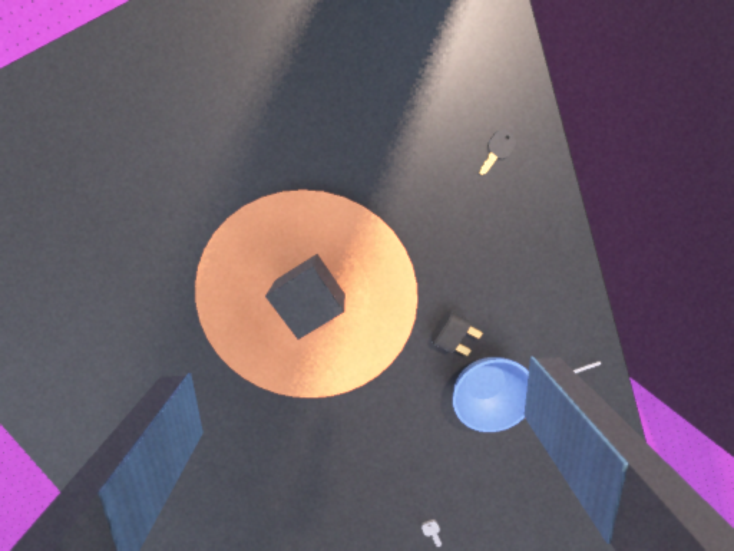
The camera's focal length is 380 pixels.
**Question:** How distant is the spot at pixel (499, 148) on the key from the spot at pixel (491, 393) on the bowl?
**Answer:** 258 millimetres

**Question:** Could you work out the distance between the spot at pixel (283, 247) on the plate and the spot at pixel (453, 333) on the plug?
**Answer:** 188 millimetres

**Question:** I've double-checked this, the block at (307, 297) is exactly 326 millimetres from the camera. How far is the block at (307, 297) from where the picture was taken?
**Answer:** 326 millimetres

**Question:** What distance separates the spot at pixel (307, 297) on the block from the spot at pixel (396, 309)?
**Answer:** 94 millimetres

